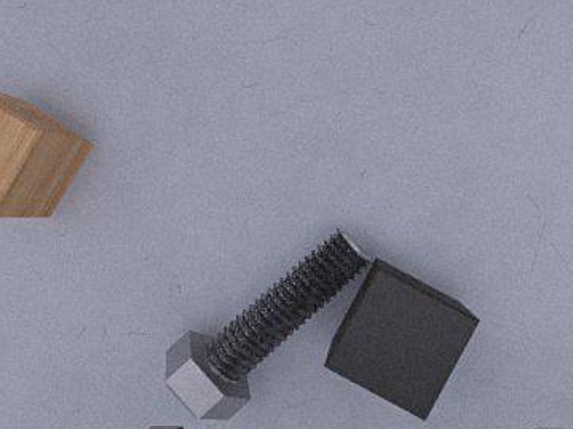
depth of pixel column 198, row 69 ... 21.9 cm.
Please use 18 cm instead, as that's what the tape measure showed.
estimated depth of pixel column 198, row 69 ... 18 cm.
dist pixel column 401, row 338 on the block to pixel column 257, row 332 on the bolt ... 4.4 cm.
